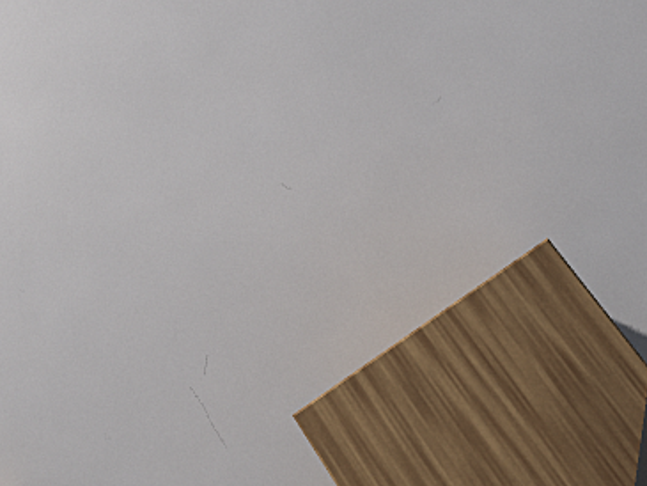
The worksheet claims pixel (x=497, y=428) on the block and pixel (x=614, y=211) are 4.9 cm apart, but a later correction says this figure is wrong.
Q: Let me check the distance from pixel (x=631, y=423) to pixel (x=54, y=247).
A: Approximately 16.8 cm
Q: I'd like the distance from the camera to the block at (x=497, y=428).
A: Approximately 16.8 cm
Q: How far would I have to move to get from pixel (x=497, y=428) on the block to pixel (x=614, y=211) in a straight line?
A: Approximately 8.8 cm
